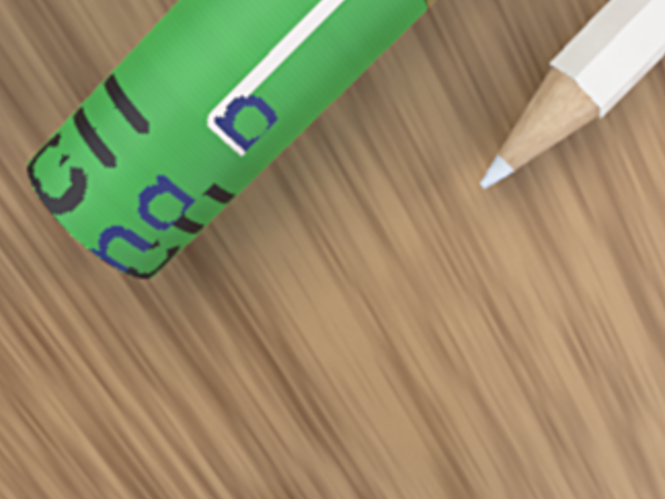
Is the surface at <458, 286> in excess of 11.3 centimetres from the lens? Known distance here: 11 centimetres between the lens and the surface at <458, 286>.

No.

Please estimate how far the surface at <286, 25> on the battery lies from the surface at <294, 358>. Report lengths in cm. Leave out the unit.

4.8

